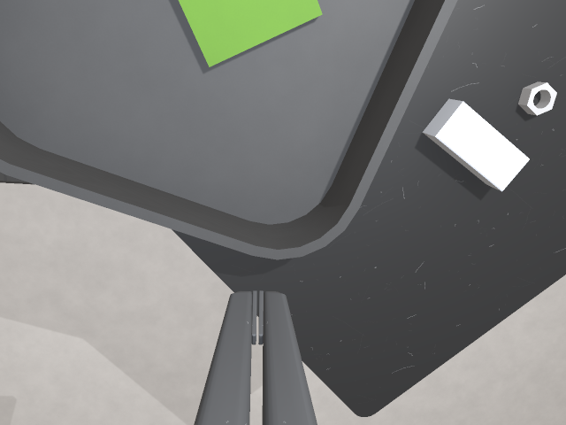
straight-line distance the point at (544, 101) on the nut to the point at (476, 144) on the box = 6.4 cm
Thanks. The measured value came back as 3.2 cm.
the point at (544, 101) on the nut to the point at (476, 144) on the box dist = 3.2 cm
